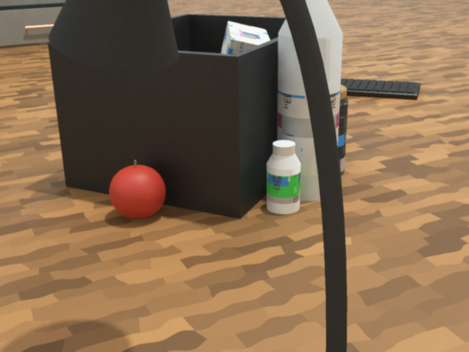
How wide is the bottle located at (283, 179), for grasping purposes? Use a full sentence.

The bottle located at (283, 179) has a width of 4.5 cm.

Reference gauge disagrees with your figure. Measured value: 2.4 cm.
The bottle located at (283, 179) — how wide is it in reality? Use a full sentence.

In reality, the bottle located at (283, 179) is 2.4 cm wide.

